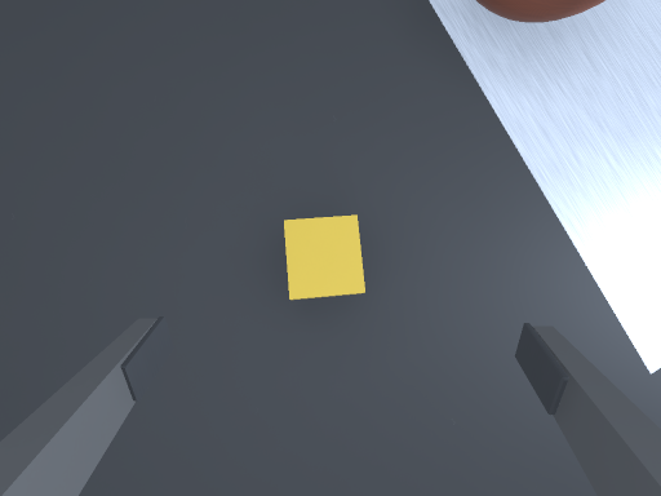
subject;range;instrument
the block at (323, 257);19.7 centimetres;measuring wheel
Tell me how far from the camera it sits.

19.7 centimetres

